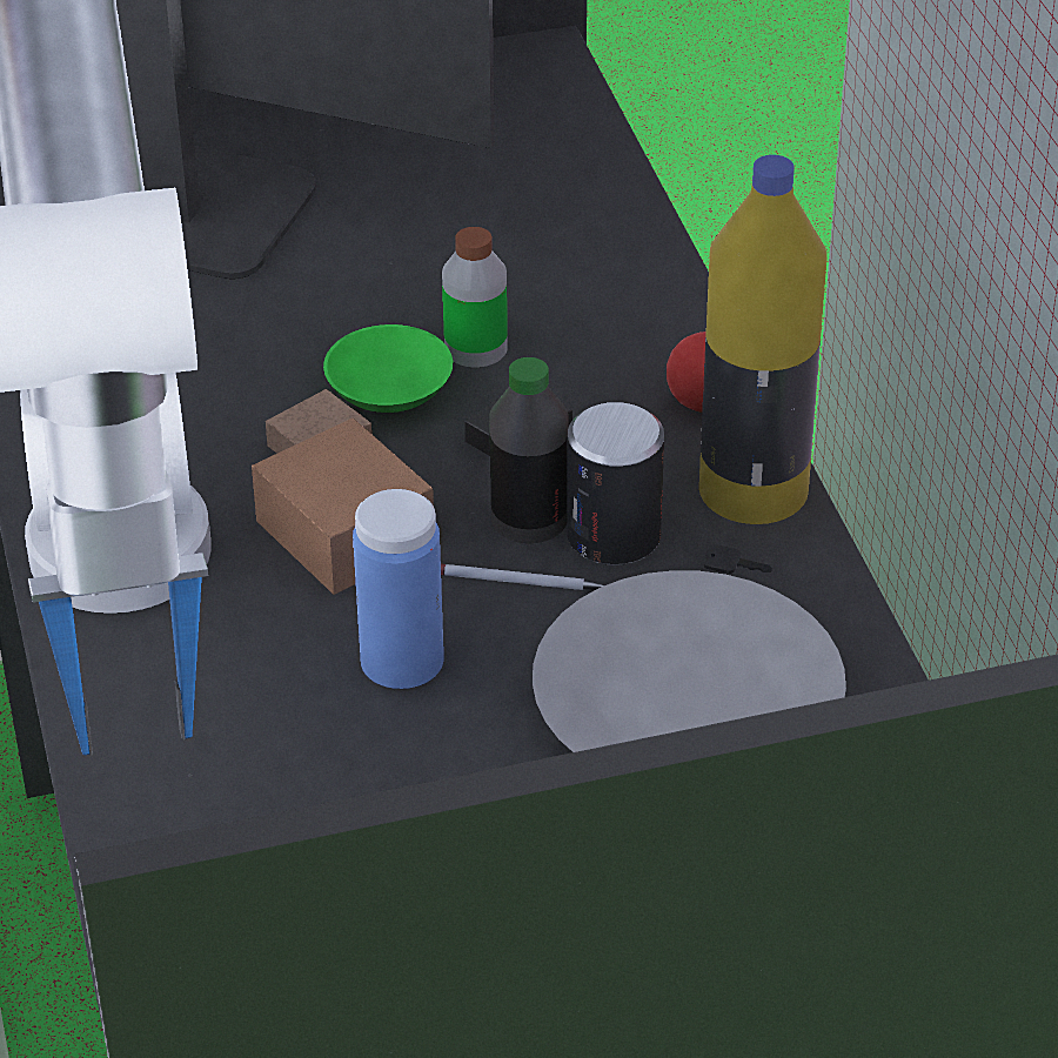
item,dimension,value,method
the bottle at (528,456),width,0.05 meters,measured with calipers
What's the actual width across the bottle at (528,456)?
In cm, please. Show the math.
Real size = 5.0 cm (given)
There's nothing to calculate: the width is 5.0 cm.
